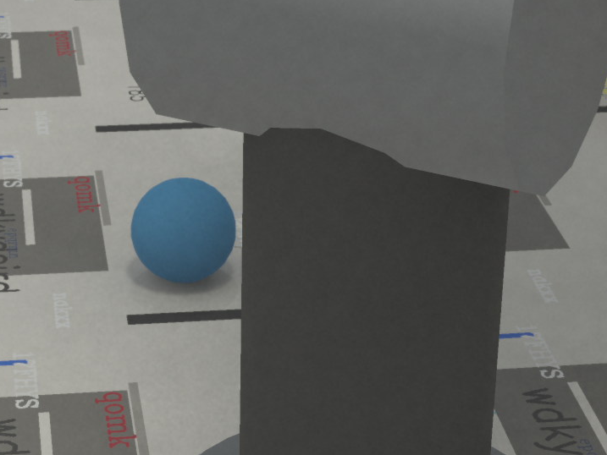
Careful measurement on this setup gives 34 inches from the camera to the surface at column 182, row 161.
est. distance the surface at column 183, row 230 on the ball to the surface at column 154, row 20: 11 inches
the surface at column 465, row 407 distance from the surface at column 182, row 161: 15 inches
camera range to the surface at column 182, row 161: 34 inches
